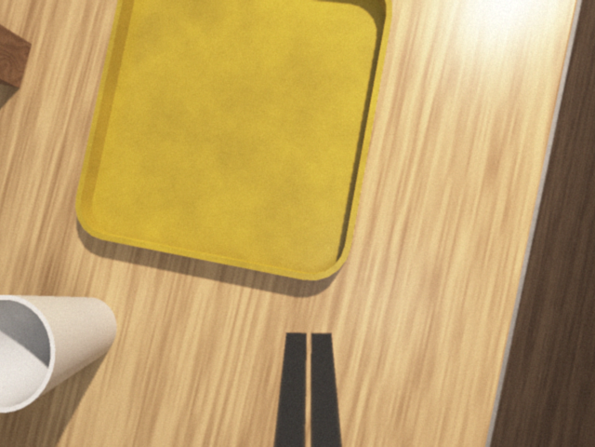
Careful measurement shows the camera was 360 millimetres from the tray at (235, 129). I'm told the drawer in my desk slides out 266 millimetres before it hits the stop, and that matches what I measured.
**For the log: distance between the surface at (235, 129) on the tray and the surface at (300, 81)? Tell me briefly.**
74 millimetres

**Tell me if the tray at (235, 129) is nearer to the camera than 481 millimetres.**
Yes

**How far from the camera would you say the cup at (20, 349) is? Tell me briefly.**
333 millimetres.

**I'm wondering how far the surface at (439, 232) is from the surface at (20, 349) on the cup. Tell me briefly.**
Straight line: 366 millimetres.

